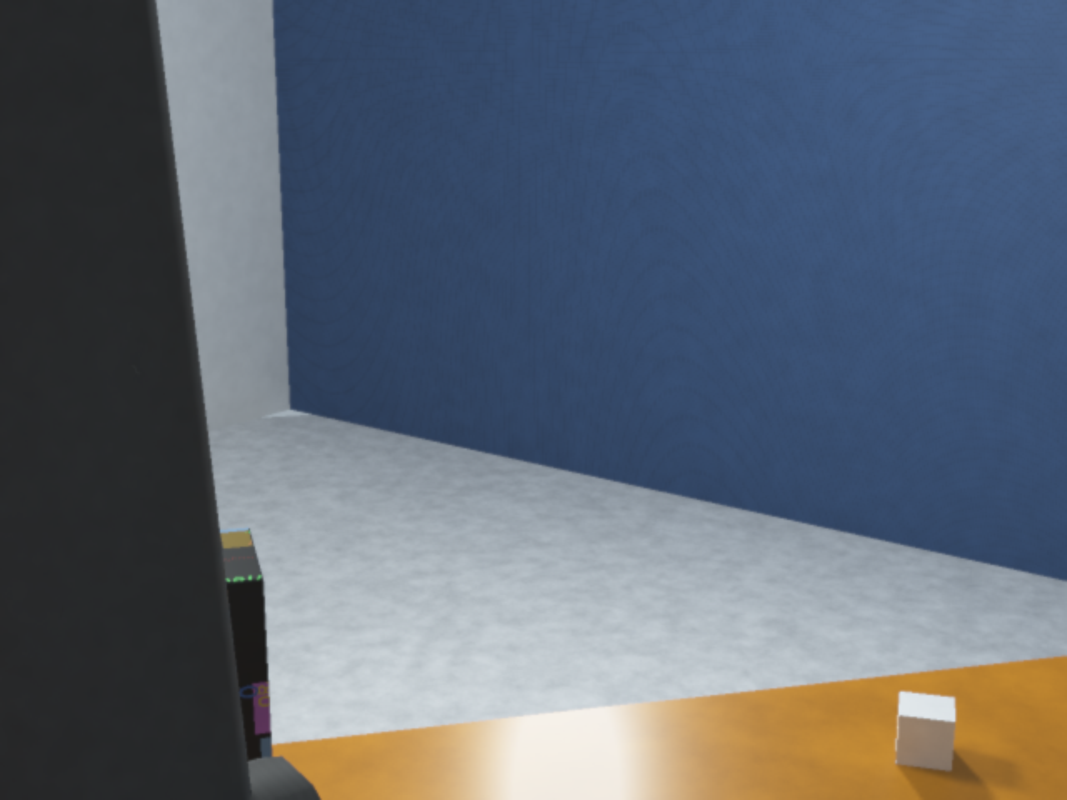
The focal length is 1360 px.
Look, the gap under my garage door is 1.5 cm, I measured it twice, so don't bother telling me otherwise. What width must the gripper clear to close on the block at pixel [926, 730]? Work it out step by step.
Depth ≈ 79.9 cm
Endpoints: (896, 729), (955, 733)
Size in the image = √((955 - 896)² + (733 - 729)²) = 59 px
Actual size = depth × size in the image / focal length = 79.9 × 59 / 1360 = 3.5 cm
